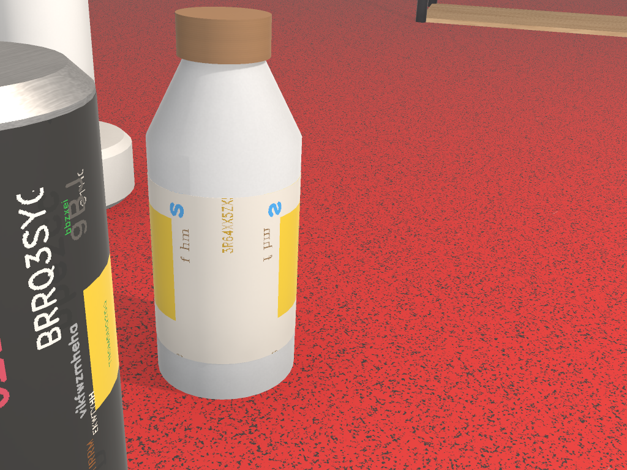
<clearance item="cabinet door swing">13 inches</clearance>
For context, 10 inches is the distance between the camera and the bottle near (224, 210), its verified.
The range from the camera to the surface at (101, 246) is 6 inches.
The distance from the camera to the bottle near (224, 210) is 10 inches.
